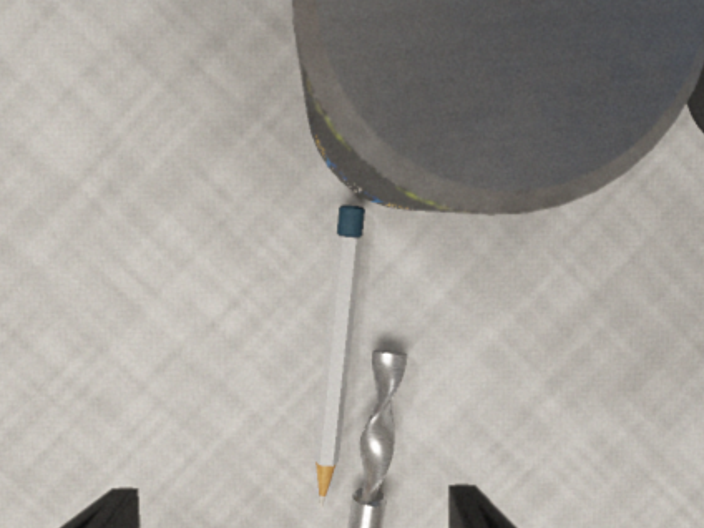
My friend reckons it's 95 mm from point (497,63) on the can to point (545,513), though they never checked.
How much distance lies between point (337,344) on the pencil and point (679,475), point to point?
Straight line: 142 mm.
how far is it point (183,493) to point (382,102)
My estimate is 176 mm.
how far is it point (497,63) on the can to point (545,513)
It comes to 187 mm.
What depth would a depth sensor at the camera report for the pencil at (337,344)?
Estimated at 204 mm.
